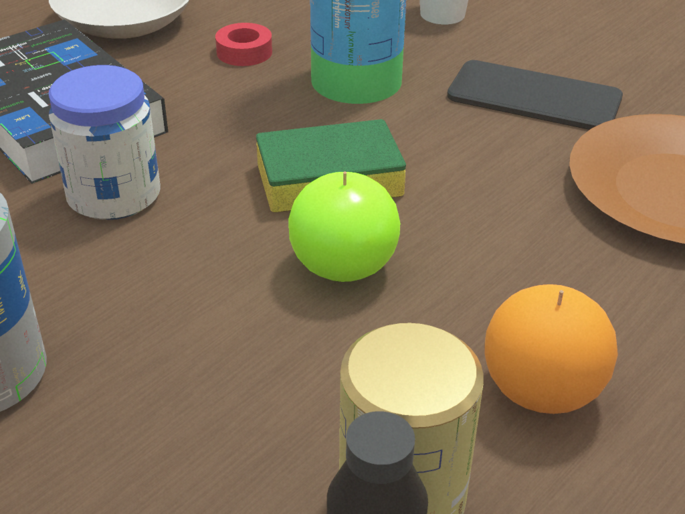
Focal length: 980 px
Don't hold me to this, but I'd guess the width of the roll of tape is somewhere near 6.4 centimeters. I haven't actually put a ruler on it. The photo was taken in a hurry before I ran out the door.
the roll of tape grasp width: 5.5 centimeters
